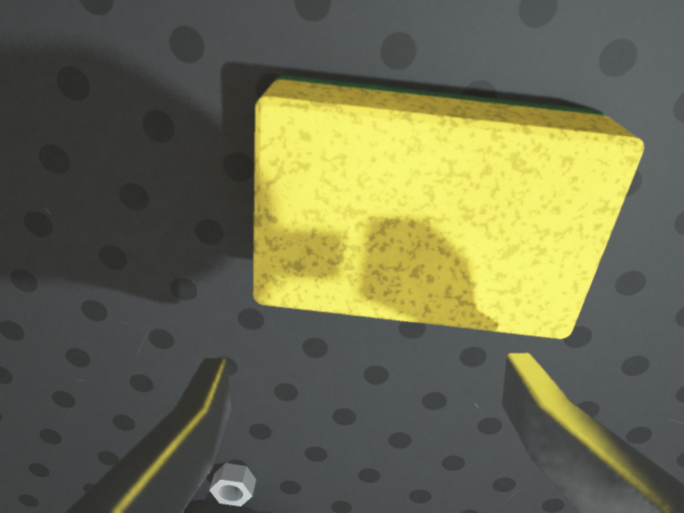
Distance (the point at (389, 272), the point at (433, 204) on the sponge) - 2.7 cm
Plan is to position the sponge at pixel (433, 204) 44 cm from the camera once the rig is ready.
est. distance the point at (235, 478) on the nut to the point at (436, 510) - 10.8 cm
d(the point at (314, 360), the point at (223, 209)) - 8 cm
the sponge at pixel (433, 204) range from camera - 15.9 cm
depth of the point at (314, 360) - 23.5 cm
